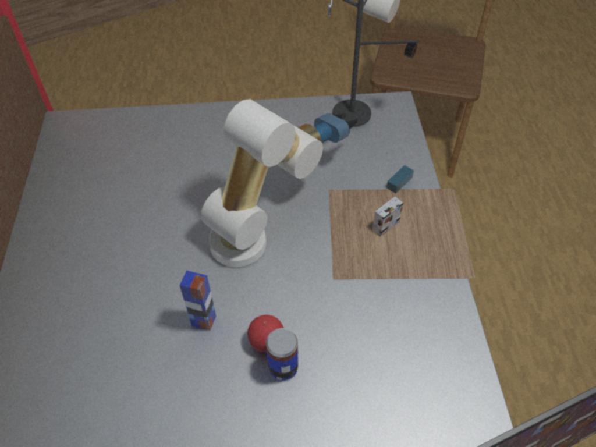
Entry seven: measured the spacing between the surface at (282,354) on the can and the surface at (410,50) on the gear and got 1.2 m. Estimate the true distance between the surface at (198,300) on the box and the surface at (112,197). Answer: 0.73 m.
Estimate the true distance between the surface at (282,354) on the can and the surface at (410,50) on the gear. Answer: 1.2 m.
